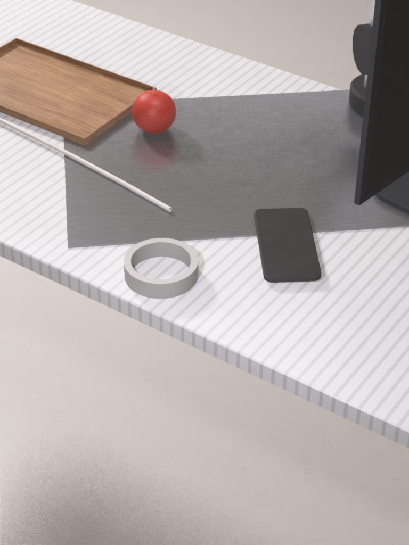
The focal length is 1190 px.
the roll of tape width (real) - 0.09 m
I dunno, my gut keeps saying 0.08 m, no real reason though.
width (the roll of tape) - 0.09 m
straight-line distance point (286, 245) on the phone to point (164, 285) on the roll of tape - 0.18 m
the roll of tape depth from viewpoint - 1.46 m
